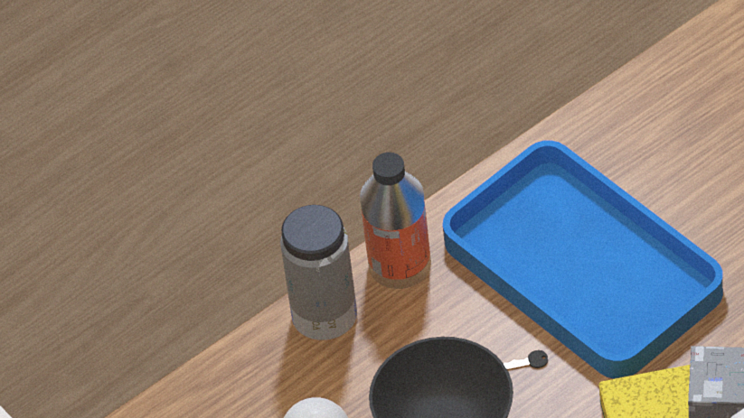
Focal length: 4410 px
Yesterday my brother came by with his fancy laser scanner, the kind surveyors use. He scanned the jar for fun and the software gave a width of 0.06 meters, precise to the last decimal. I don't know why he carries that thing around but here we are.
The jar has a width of 0.06 meters.
